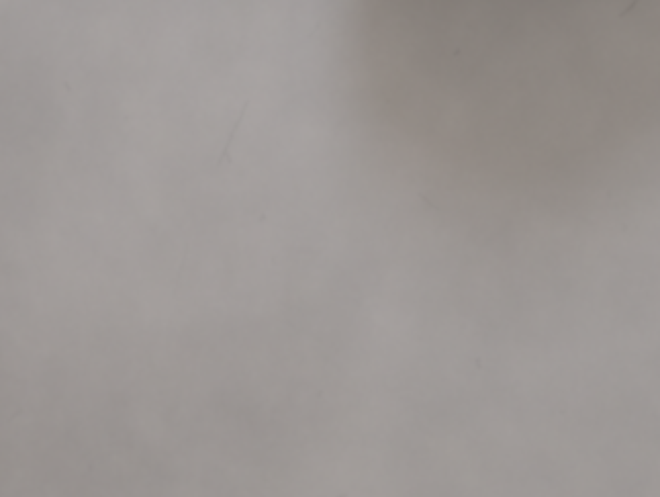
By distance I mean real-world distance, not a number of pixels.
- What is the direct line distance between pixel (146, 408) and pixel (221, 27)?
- 5.8 inches
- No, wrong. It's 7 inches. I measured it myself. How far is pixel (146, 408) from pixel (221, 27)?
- 7 inches
